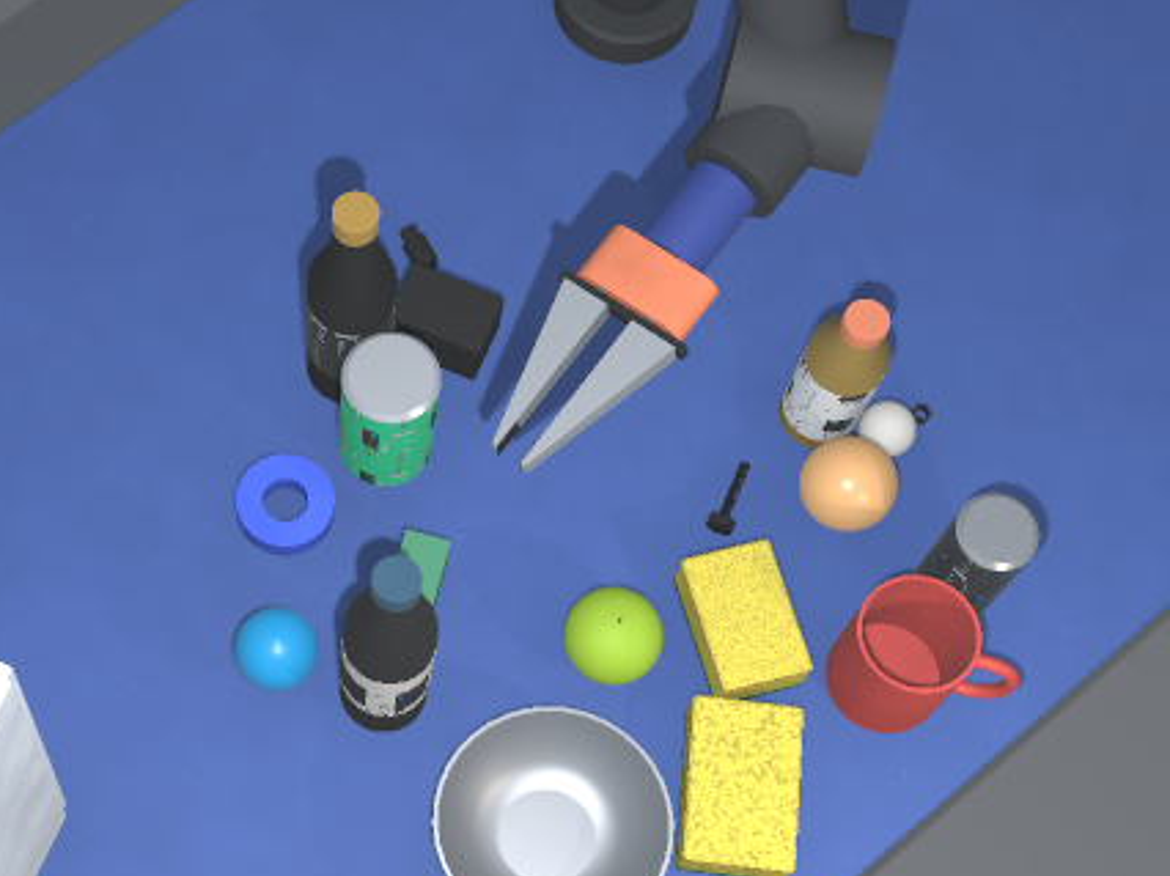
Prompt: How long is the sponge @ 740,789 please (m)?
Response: 0.12 meters

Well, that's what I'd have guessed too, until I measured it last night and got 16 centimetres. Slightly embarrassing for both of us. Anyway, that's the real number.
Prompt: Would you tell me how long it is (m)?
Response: 0.16 meters

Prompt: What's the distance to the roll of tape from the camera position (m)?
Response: 2.19 meters

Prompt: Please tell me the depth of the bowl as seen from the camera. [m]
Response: 2.1 meters

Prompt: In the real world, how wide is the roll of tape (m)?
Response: 0.09 meters

